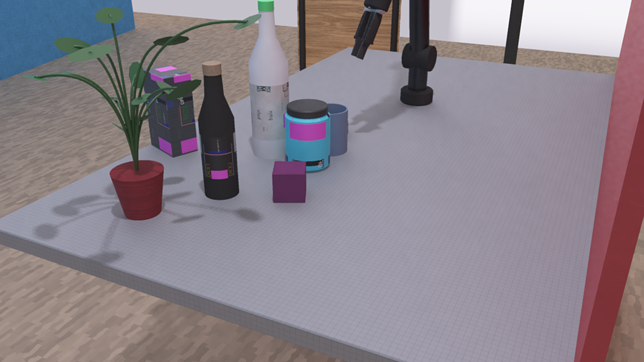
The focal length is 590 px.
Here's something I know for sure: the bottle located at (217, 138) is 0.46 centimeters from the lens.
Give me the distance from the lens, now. It looks closer to 95.9 centimeters, so I'd double-check that 0.46 centimeters.
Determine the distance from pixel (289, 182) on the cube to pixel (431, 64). 64.3 centimeters
